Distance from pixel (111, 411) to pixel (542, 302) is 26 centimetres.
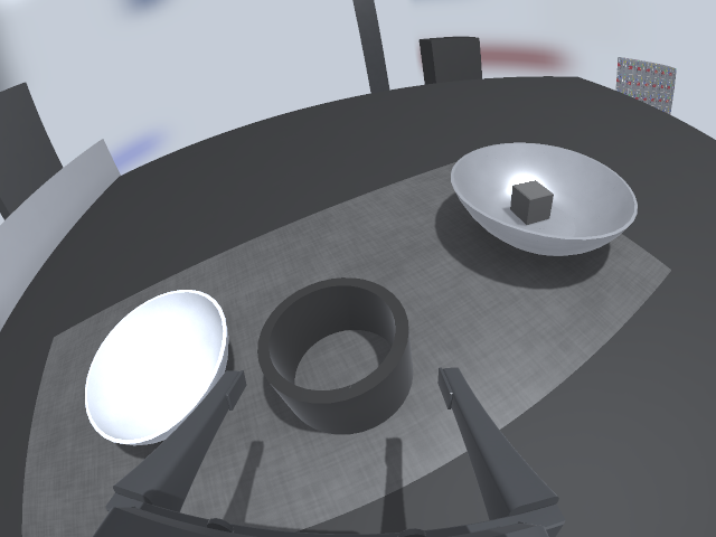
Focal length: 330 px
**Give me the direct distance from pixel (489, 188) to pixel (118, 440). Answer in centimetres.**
29.4

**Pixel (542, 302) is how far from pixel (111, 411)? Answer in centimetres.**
26

